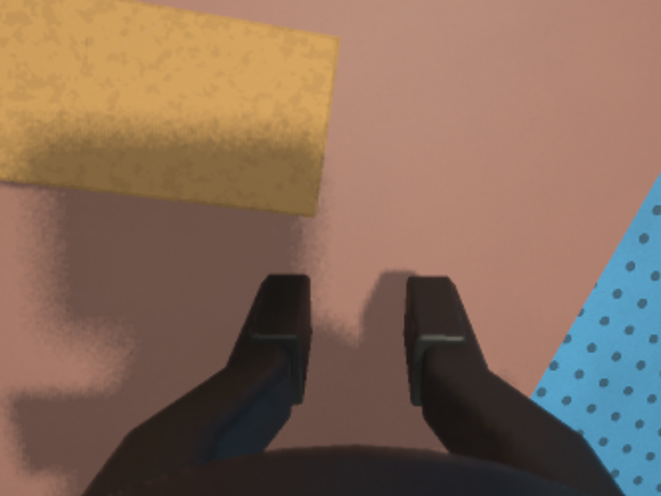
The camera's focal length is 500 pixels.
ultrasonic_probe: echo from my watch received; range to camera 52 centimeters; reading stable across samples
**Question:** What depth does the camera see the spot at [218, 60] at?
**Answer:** ~9.3 centimeters

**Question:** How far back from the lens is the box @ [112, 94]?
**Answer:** ~9.4 centimeters

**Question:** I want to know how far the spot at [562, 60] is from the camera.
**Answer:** ~11.8 centimeters

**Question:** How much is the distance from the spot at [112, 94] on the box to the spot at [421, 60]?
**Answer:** ~6.8 centimeters

